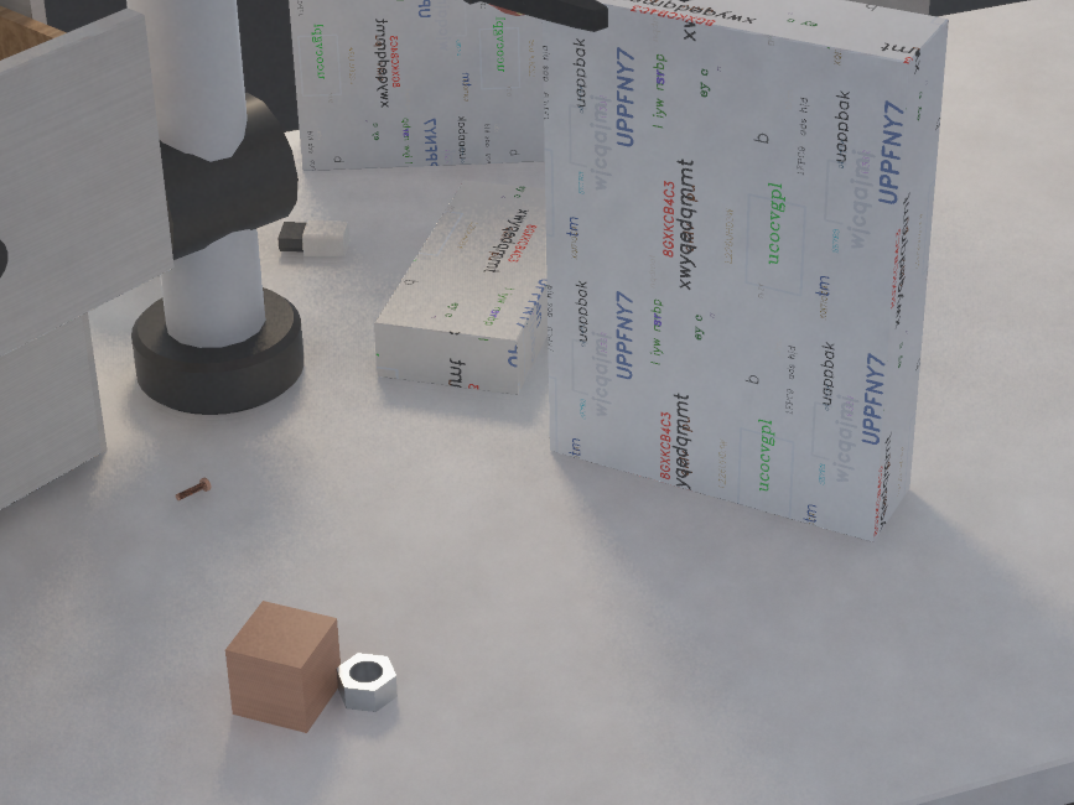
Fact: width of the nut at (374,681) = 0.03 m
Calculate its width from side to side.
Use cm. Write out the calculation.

Physical span = 3.0 cm, as given
No estimate is needed, so the answer is 3.0 cm.
